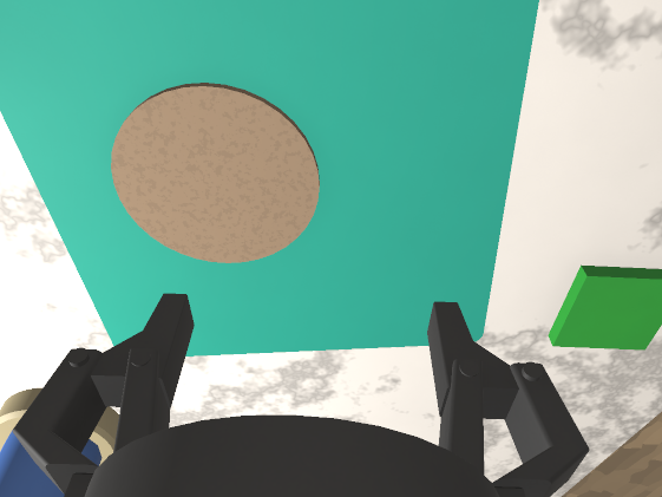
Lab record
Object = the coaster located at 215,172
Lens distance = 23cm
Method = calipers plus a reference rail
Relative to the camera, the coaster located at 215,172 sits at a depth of 23cm.
